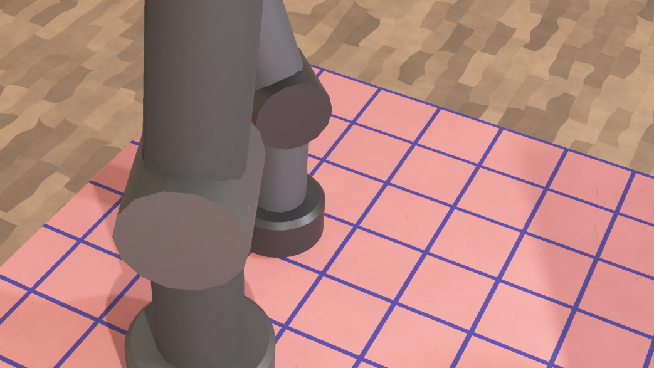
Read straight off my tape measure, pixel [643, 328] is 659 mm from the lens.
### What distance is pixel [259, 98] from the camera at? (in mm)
607 mm.

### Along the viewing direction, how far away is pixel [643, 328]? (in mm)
659 mm.

